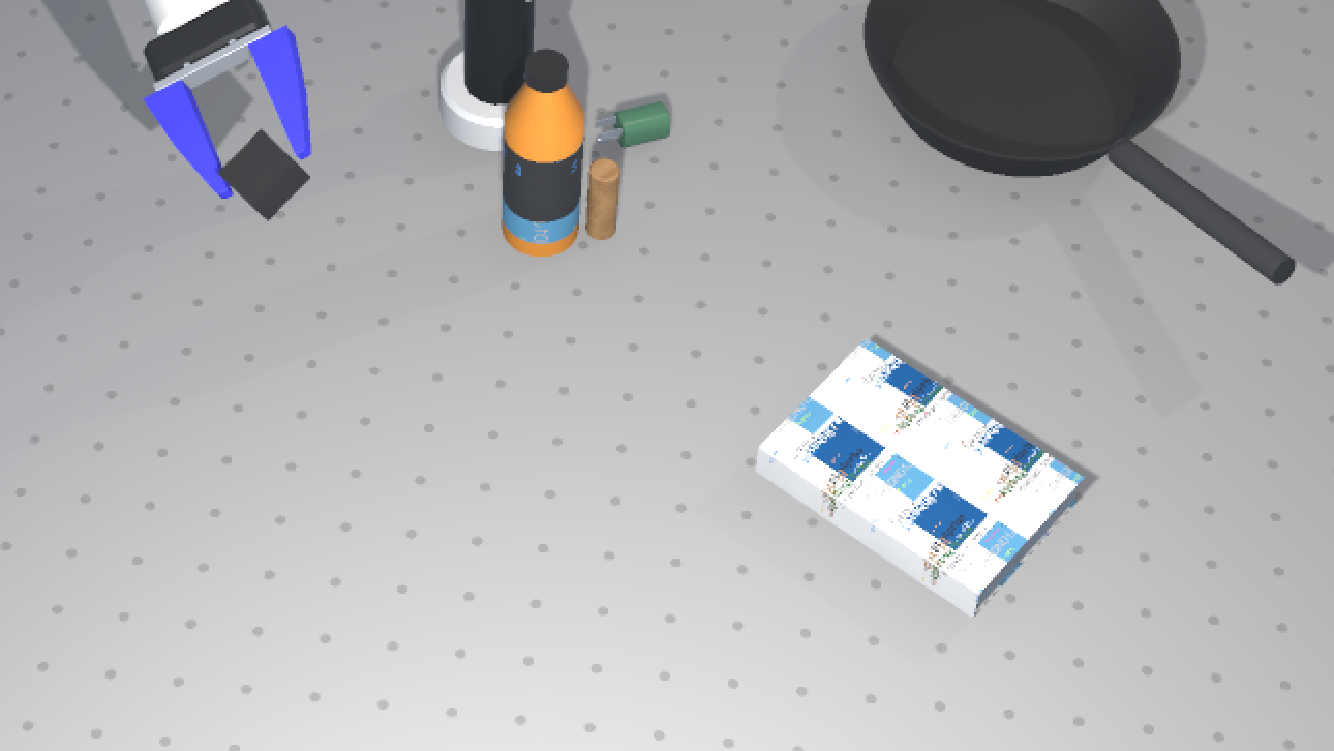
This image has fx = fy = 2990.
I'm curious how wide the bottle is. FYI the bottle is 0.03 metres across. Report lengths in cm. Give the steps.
Real size = 3.0 cm, as given
So the width is 3.0 cm.
